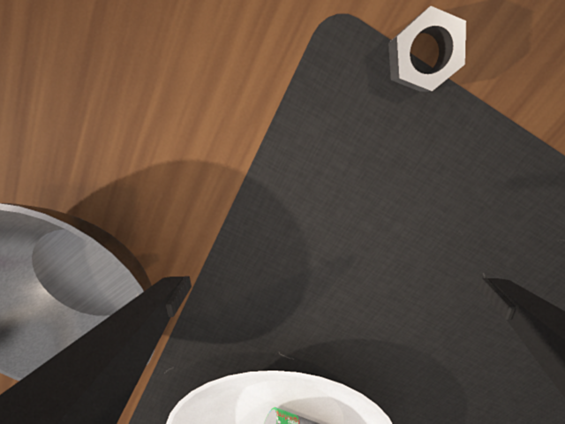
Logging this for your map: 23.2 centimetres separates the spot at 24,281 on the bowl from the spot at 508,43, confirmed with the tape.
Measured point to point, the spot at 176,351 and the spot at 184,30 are 16 centimetres apart.
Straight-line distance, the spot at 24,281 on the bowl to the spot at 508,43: 23.2 centimetres.
